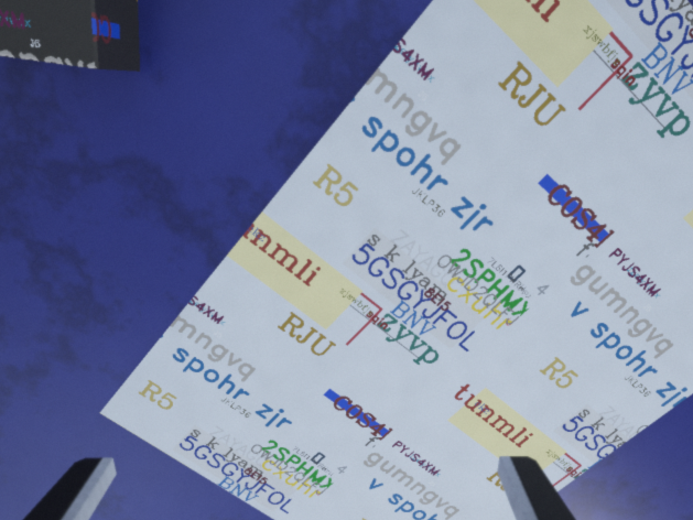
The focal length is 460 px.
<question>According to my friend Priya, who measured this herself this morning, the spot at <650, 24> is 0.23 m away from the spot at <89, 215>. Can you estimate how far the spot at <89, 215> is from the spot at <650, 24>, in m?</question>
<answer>According to the information above, 0.23 m.</answer>
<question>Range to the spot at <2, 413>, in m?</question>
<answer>That's 0.234 m.</answer>
